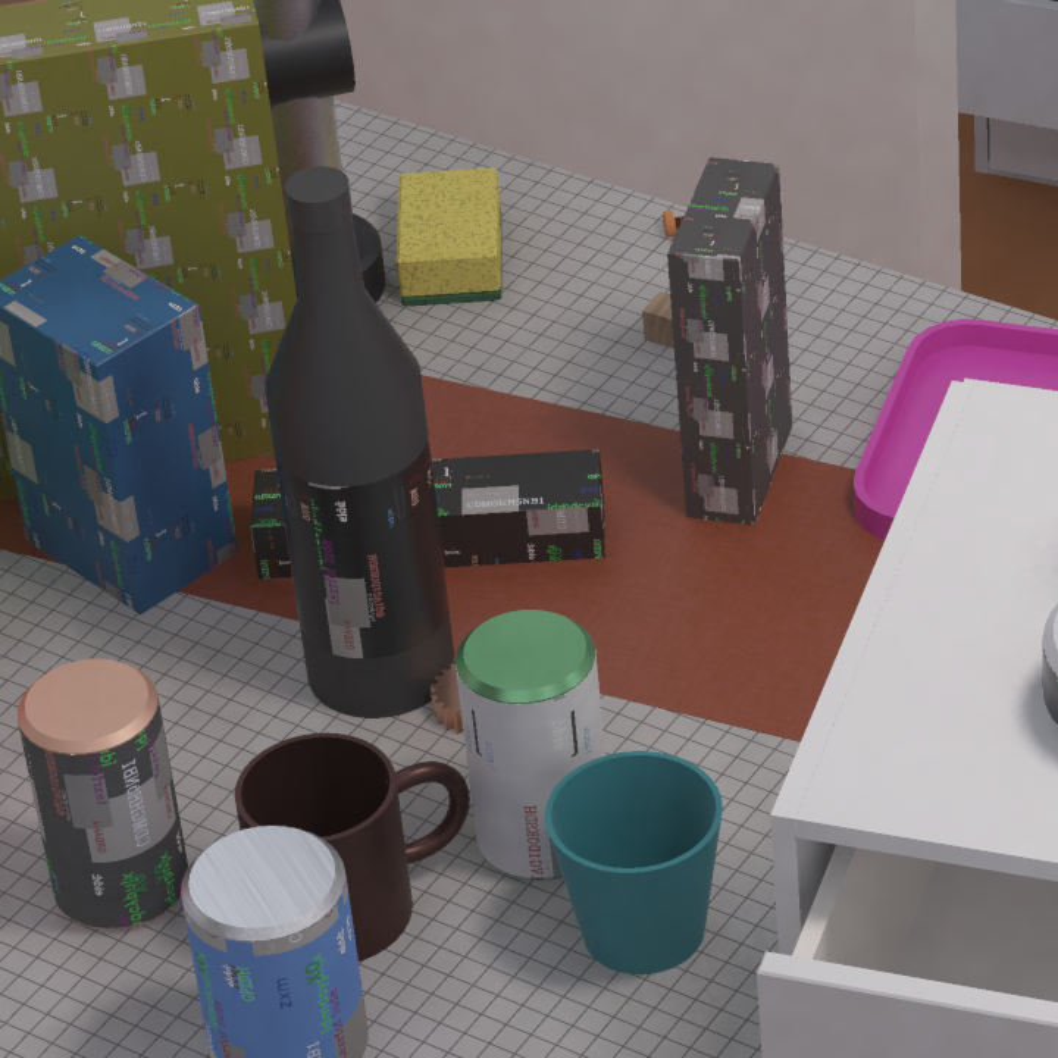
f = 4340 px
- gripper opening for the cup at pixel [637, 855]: 0.07 m
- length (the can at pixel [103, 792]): 0.13 m
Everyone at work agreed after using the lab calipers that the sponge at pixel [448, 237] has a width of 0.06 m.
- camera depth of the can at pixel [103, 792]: 2.07 m
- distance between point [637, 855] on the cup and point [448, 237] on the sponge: 0.53 m
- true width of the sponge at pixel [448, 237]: 0.06 m
